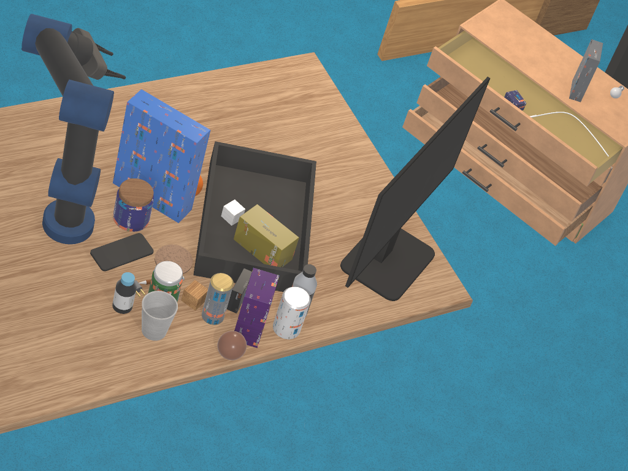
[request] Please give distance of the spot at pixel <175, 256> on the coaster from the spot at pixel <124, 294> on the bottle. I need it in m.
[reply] 0.23 meters
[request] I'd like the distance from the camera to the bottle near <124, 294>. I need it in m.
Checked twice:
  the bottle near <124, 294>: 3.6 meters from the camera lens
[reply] 3.6 meters
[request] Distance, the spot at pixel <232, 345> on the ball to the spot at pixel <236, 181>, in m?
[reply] 0.56 meters
